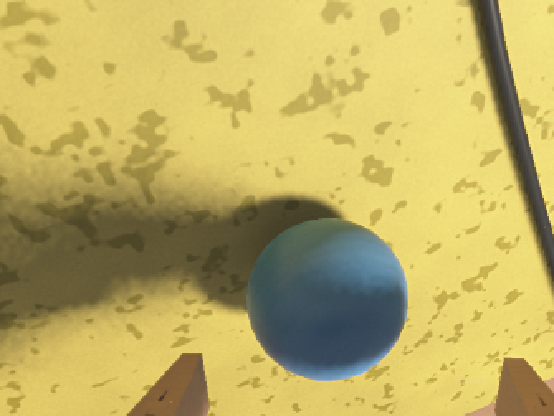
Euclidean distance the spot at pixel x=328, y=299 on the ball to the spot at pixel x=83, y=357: 0.082 m
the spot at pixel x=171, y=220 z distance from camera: 0.149 m
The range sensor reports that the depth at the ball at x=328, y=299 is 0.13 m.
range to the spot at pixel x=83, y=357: 0.173 m
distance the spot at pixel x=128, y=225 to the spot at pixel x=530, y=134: 0.118 m
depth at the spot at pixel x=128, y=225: 0.149 m
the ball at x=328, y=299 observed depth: 0.13 m
